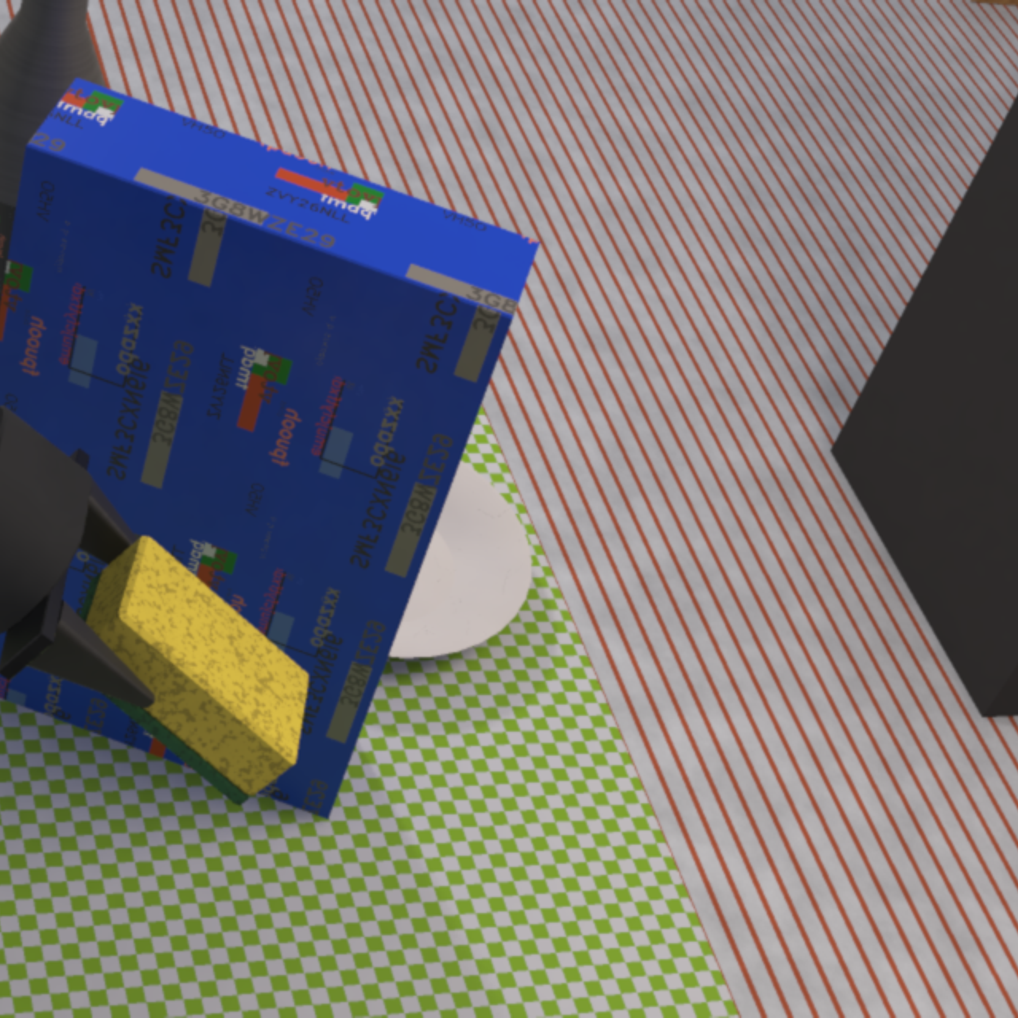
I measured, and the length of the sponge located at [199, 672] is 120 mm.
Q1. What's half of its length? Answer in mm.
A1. 60 mm

